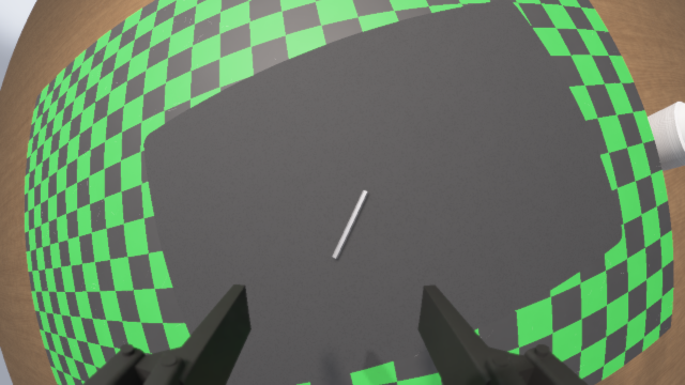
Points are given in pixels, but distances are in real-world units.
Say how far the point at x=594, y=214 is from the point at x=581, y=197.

25 millimetres

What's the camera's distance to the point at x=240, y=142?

257 millimetres

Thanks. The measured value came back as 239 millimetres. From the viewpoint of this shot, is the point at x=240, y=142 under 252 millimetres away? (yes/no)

yes

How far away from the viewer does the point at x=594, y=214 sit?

191 millimetres

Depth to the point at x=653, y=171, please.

182 millimetres

